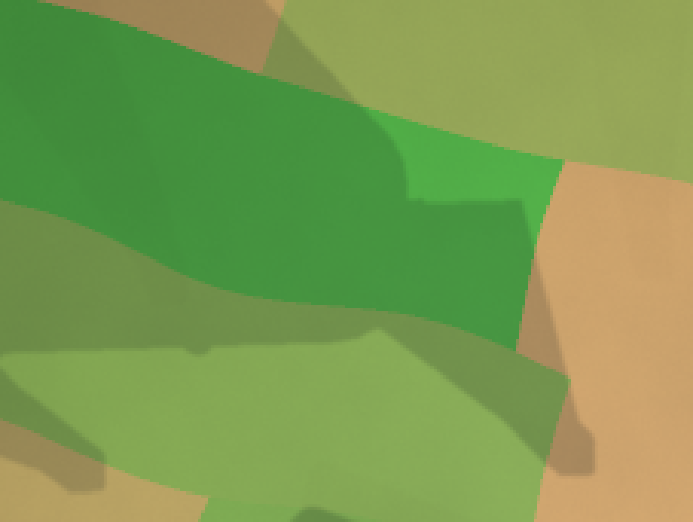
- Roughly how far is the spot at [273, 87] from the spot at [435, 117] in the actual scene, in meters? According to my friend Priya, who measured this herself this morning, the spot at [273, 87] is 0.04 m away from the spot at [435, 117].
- Using the given value, 0.04 m.
